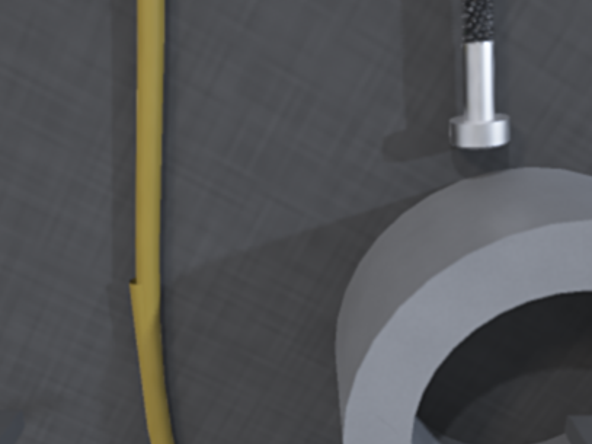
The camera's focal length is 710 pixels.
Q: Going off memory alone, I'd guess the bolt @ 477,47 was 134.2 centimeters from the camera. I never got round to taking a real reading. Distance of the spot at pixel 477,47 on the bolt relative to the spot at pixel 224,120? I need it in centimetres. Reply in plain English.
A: Straight-line distance, the spot at pixel 477,47 on the bolt to the spot at pixel 224,120: 6.7 centimeters.
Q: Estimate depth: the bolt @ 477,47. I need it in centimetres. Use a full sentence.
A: The camera depth at the bolt @ 477,47 is 17.3 centimeters.
